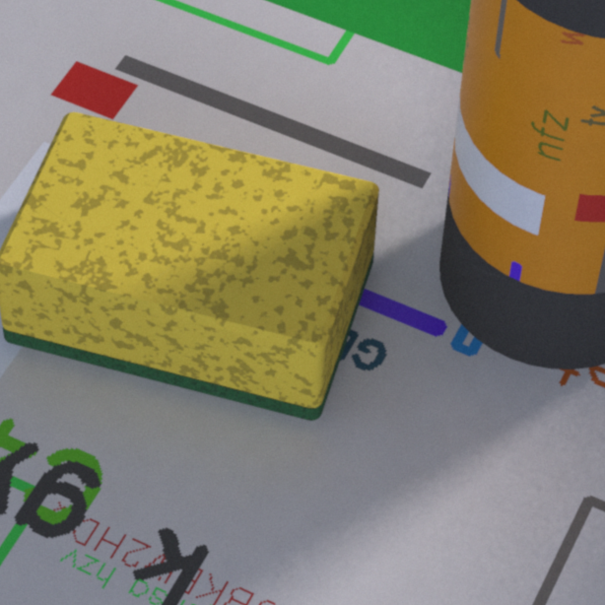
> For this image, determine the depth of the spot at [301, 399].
0.645 m
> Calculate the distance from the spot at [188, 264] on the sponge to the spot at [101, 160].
0.05 m
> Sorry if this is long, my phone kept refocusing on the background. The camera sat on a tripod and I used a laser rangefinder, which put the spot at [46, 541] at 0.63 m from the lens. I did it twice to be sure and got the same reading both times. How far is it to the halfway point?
0.315 m
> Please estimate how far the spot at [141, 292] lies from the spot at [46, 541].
0.08 m
